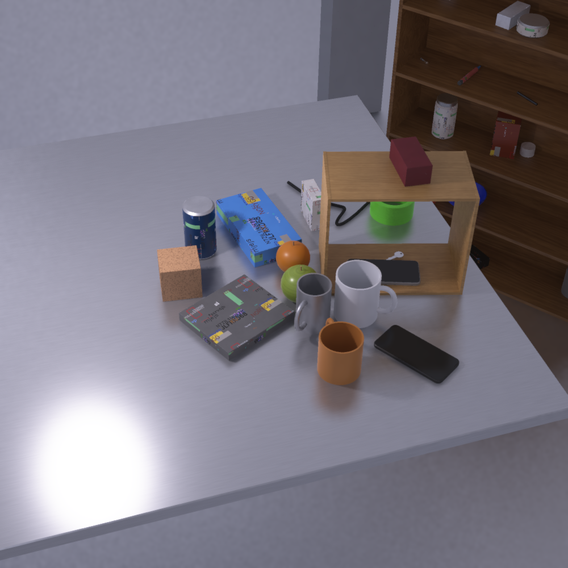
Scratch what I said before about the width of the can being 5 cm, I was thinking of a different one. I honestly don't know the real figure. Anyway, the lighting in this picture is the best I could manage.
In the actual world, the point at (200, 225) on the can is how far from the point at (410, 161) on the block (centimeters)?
45
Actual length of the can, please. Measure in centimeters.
13
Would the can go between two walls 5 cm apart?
Nope.
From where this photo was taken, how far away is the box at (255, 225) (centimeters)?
204
